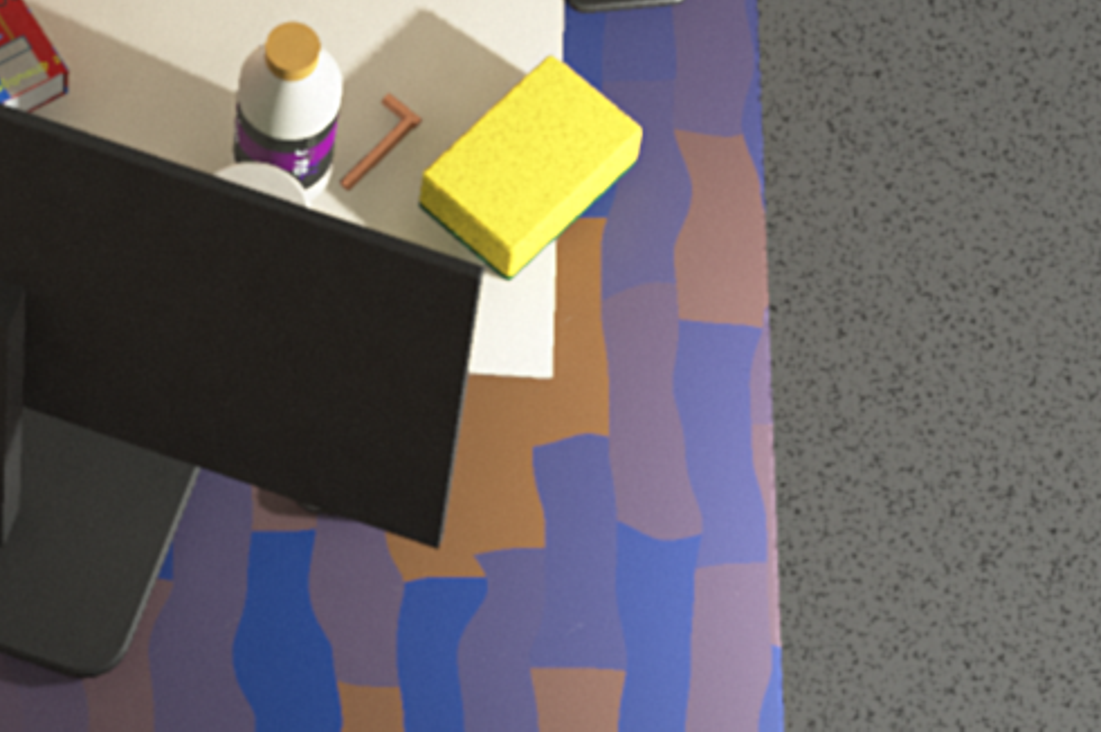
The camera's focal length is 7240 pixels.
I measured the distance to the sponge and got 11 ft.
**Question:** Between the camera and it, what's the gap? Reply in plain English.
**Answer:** The answer is 11 ft.

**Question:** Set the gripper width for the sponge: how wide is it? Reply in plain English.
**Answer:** 0.2 ft

